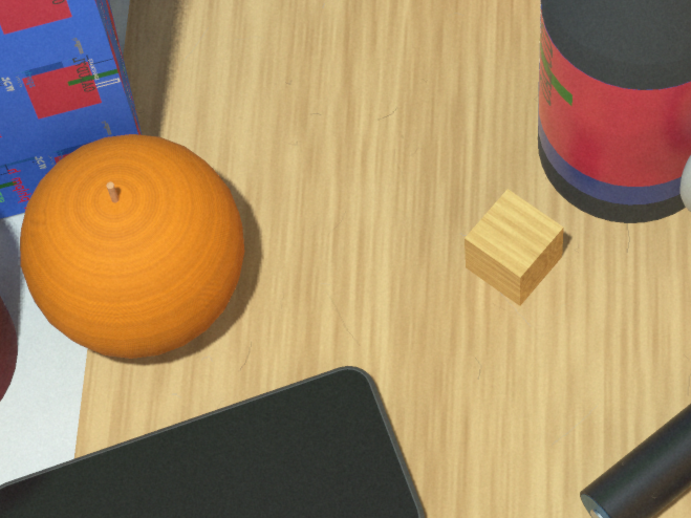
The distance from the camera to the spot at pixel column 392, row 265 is 76.6 cm.
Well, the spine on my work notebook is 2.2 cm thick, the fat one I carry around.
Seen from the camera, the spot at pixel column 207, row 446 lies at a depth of 73.3 cm.
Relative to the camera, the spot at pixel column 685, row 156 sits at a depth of 72.8 cm.
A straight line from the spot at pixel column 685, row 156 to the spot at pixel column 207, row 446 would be 19 cm long.
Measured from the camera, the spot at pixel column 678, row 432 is 71.1 cm away.
